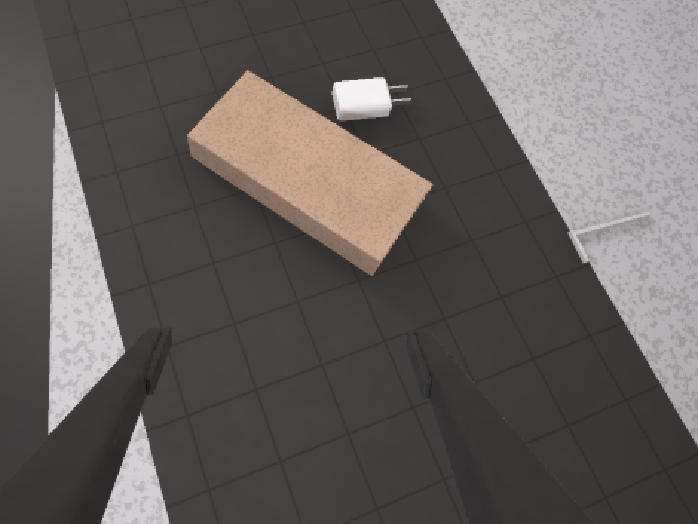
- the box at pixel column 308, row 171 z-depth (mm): 390
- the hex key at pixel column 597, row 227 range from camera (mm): 439
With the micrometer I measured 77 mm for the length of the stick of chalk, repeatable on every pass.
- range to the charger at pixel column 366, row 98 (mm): 433
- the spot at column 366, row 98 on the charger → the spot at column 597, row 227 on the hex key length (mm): 199
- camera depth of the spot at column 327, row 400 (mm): 372
